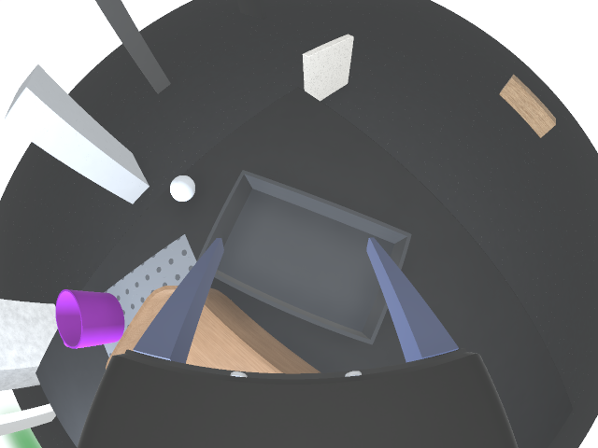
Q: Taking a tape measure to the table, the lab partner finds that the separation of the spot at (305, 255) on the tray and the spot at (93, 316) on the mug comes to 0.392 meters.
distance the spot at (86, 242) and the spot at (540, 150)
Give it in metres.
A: 4.751 m.
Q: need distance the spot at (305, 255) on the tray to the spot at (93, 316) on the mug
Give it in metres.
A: 0.392 m.
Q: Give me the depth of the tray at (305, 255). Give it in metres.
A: 0.36 m.
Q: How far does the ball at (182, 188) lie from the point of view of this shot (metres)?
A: 0.362 m.
